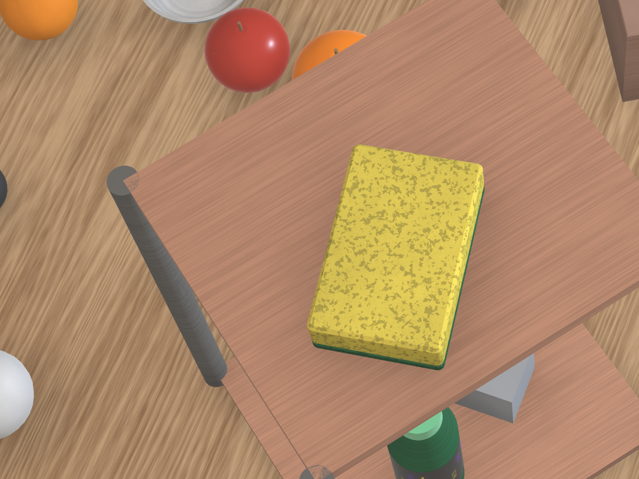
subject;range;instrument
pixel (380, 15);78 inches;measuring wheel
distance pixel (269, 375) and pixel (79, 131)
About 26.9 inches.
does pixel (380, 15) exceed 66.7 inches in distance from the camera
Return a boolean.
True
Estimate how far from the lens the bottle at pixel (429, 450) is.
About 63.3 inches.
